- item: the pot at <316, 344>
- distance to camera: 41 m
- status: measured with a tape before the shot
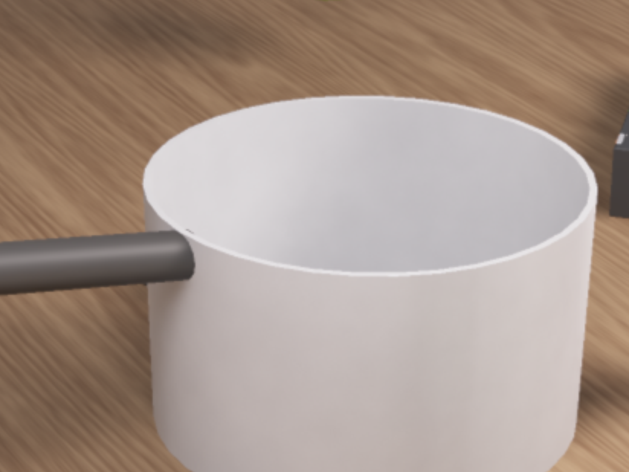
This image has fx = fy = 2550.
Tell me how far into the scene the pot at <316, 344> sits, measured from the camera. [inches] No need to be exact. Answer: It looks closer to 41 in, so I'd double-check that 41 m.
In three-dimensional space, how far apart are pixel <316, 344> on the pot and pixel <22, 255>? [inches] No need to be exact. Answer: 5 in
